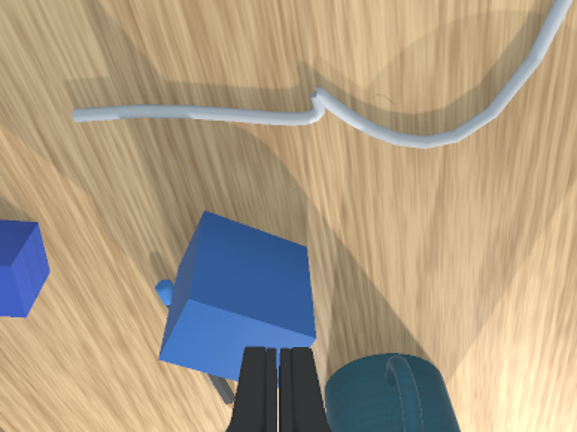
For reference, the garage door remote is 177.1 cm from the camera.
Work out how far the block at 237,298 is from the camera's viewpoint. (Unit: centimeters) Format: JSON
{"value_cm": 22.5}
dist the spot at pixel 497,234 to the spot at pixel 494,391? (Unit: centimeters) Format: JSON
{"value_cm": 15.1}
